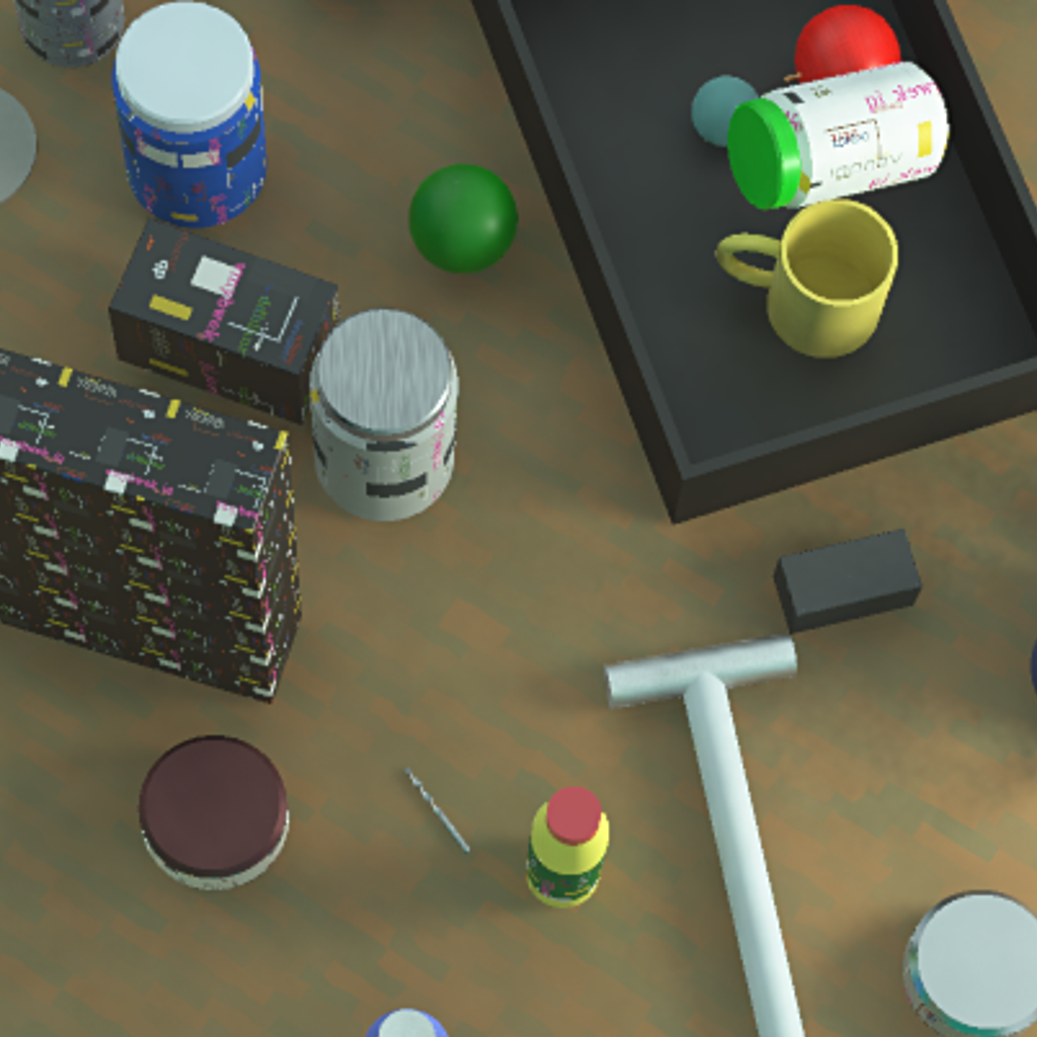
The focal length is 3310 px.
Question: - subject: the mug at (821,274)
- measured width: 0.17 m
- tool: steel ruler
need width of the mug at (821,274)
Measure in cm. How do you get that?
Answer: True size ~ 17.0 cm (given)
No estimate is needed, so the answer is 17.0 cm.
